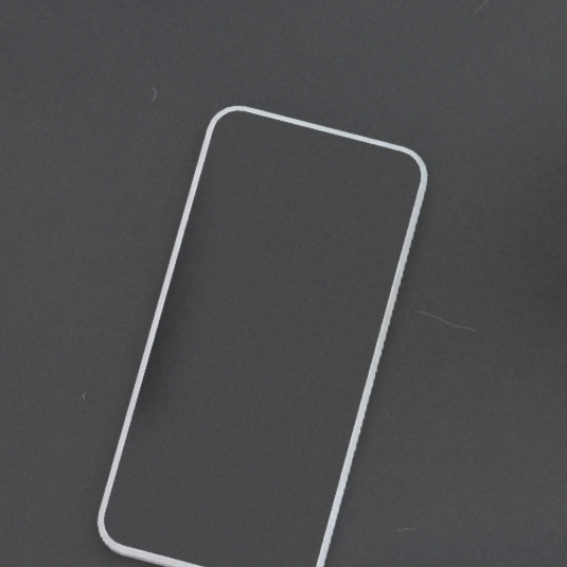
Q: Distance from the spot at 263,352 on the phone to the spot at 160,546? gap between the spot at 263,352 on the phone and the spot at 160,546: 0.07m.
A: 0.07m
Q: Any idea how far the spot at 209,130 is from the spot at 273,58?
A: Approximately 0.03m
